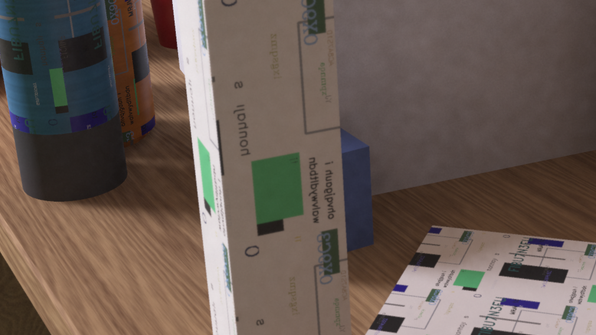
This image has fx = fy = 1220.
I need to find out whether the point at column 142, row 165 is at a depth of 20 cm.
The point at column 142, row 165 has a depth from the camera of 72 cm.
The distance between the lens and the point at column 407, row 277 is 54 cm.
